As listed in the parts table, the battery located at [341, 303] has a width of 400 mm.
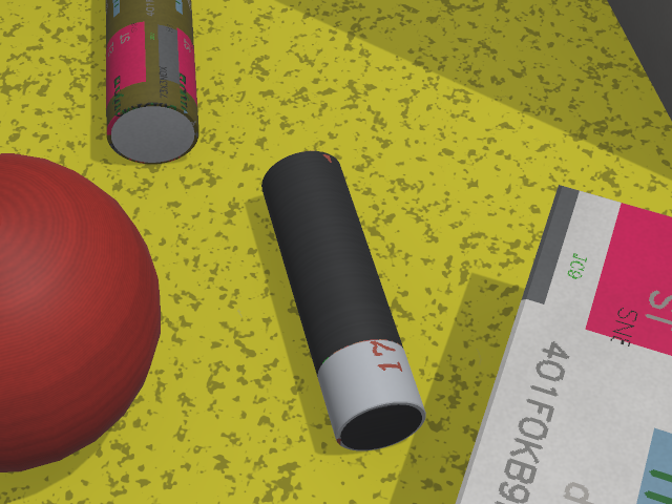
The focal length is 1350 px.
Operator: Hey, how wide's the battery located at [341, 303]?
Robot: I think there's been a mix-up: it looks like 18 mm, not 400 mm.
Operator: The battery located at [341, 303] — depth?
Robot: 269 mm
